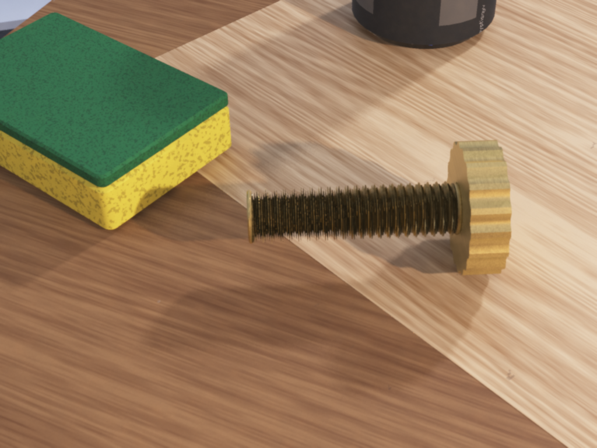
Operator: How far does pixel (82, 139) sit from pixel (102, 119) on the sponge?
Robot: 0.5 inches
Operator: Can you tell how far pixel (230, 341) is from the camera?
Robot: Depth: 13.7 inches.
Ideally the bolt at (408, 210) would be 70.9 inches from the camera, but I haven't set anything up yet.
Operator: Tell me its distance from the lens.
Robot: Roughly 13.9 inches.
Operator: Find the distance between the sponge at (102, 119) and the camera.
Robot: It's roughly 15.6 inches from the lens.
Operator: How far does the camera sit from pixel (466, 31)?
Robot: Maybe 18.8 inches.
